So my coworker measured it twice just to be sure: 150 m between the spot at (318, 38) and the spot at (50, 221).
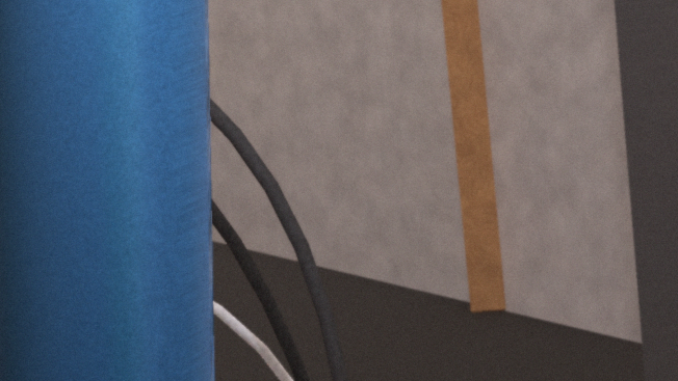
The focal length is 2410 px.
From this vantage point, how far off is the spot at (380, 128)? roughly 176.9 inches
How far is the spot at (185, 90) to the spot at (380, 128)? roughly 149.3 inches
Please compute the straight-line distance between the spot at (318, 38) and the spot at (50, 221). 150 m can't be right. It looks like about 154.2 inches.
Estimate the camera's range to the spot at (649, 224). roughly 112.4 inches
